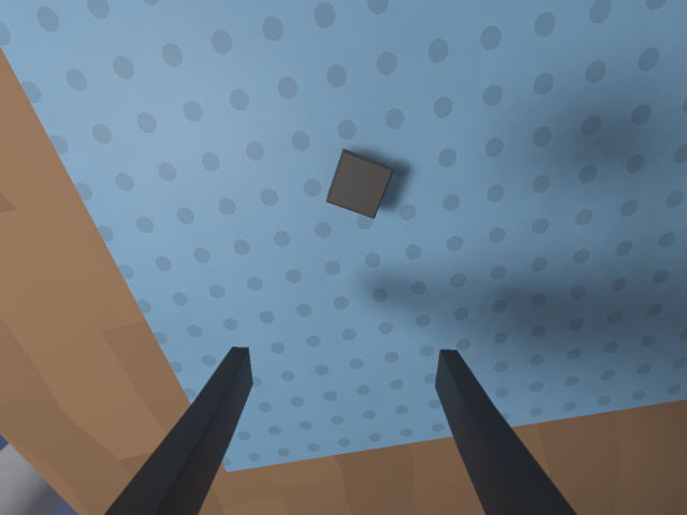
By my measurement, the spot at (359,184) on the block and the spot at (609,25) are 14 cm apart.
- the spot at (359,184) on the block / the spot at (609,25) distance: 14 cm
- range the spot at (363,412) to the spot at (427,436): 5.8 cm
